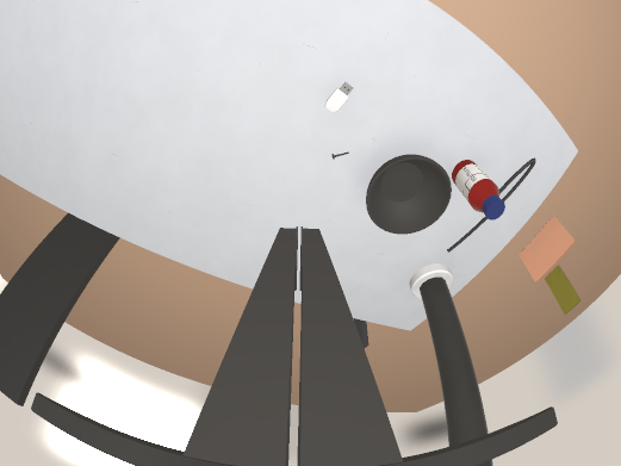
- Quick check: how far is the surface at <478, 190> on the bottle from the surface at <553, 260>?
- about 179.7 cm
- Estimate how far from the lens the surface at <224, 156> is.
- about 35.7 cm
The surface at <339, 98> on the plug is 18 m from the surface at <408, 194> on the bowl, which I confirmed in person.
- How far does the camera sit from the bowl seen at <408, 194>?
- about 38.4 cm
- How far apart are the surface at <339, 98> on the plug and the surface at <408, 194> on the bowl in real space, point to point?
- That 18 m doesn't fit this picture. I'd estimate 17.7 cm.
